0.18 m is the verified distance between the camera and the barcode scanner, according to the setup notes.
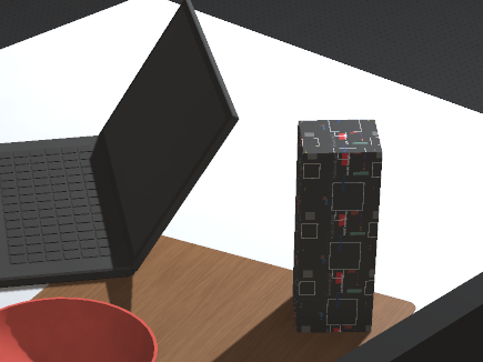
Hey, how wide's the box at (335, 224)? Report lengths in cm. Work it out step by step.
Depth ≈ 156.2 cm
Edge pixels: (294, 224), (376, 227)
Apparent span = √((376 - 294)² + (227 - 224)²) = 82 px
Focal length ≈ 1650 px
Real span = depth · apparent span / focal length = 156.2 · 82 / 1650 = 7.8 cm
